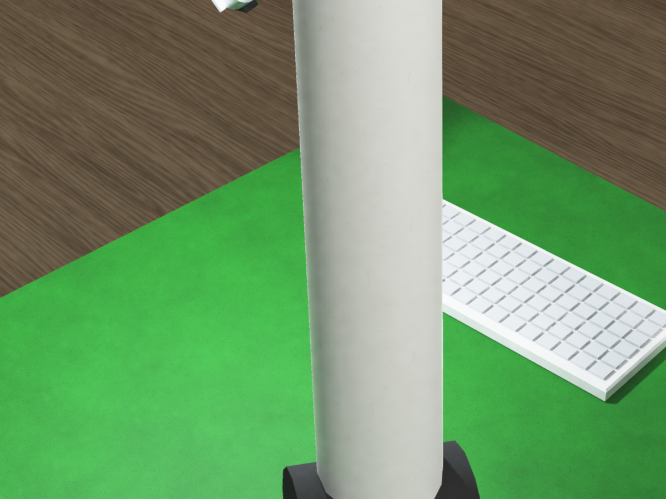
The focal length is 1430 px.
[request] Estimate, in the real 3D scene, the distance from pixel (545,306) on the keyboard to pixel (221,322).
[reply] 300 millimetres
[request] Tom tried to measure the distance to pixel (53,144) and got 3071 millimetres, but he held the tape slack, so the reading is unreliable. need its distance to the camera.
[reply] 3291 millimetres
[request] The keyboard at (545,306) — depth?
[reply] 1316 millimetres
